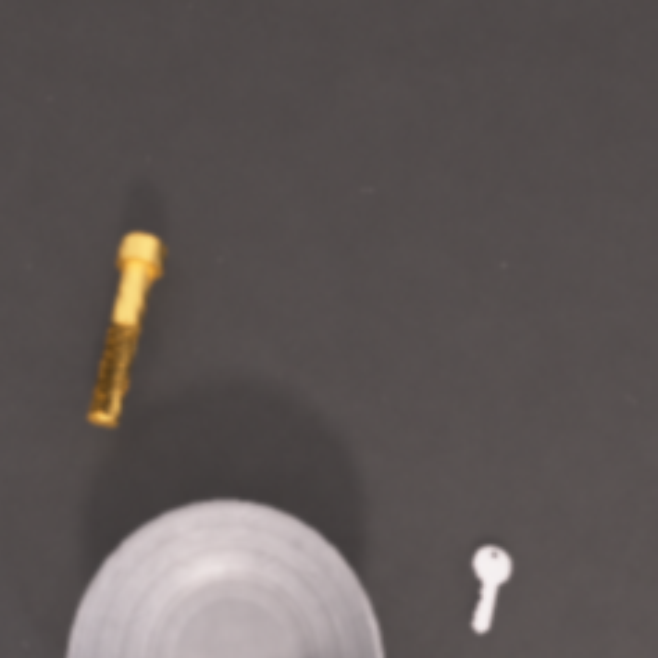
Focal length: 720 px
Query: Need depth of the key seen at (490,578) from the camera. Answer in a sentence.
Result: Its depth is about 40.2 centimeters.
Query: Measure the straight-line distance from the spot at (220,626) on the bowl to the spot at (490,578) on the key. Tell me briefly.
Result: Around 14.7 centimeters, point to point.
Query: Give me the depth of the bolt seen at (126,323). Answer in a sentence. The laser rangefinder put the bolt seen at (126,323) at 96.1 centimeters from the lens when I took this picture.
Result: You said it's 96.1 centimeters.
